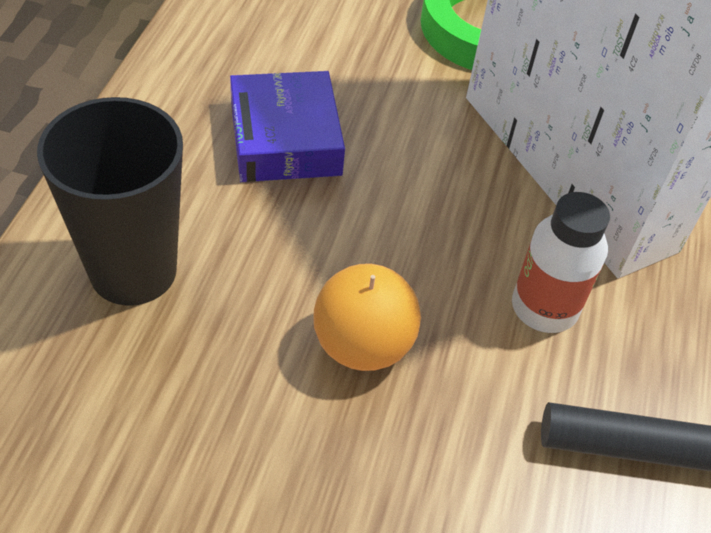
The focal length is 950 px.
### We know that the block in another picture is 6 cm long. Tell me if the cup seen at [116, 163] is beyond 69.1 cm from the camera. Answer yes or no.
No.

